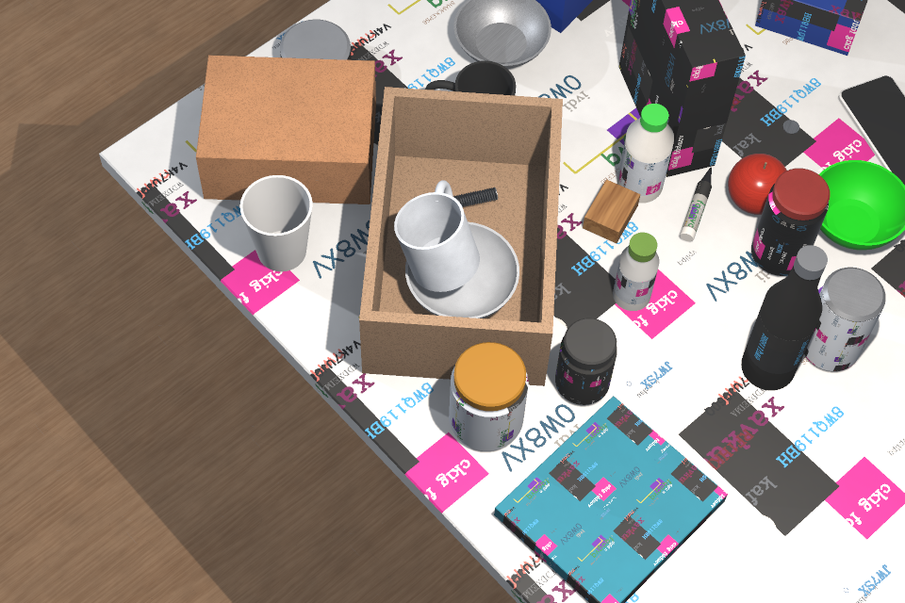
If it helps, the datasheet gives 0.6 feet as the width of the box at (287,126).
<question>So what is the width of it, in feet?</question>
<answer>0.6 feet</answer>
